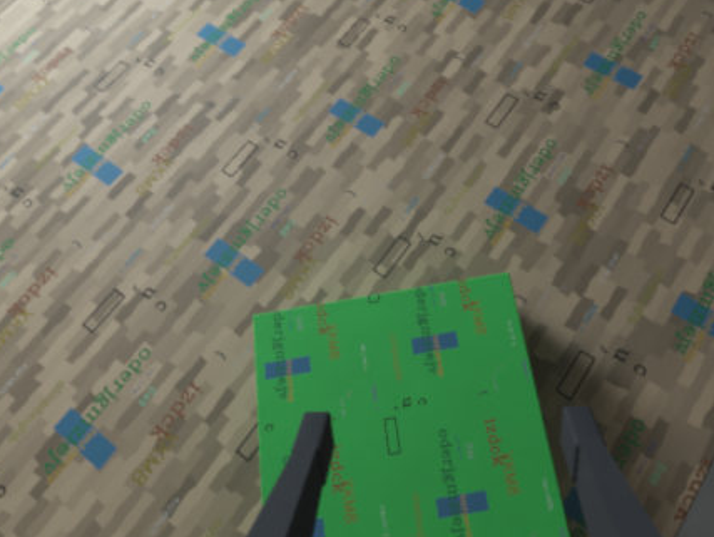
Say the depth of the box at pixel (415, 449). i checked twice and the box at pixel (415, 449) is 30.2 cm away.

It's 30.2 cm away.

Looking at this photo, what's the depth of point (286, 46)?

It's 48.8 cm away.

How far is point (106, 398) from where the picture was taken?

The depth is 40.4 cm.

